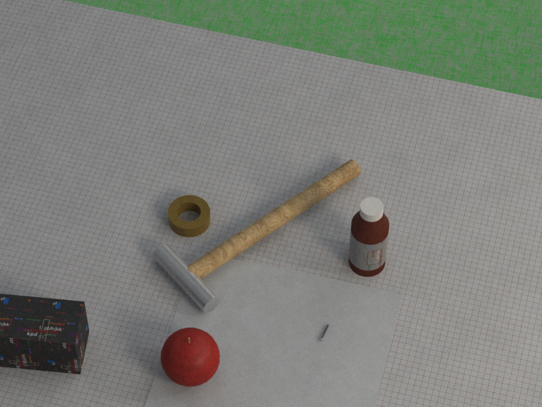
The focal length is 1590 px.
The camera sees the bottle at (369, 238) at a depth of 2.05 m.
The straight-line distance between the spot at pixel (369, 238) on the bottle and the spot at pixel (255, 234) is 0.17 m.
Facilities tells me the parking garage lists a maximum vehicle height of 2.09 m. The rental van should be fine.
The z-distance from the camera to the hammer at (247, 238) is 2.12 m.
